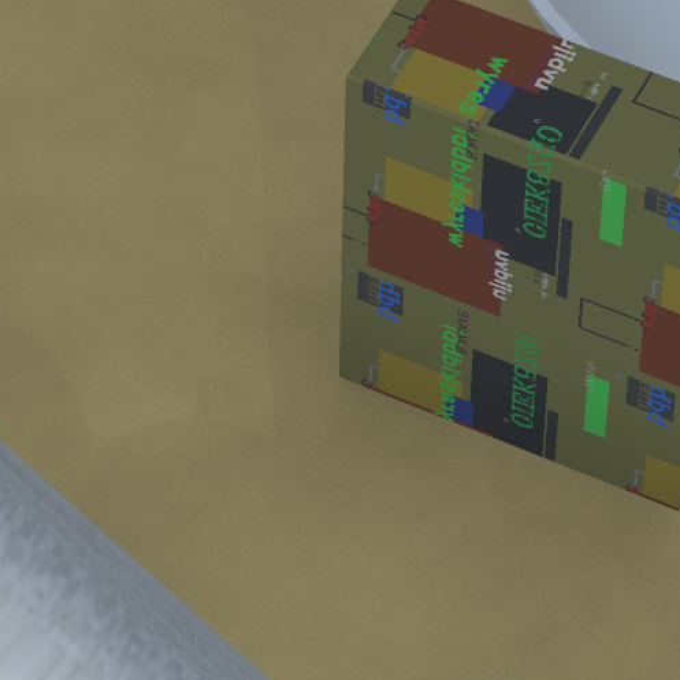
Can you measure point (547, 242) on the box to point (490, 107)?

3 cm.

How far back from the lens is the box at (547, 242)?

96.4 cm.

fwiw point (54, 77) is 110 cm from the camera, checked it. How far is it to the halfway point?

55 cm.

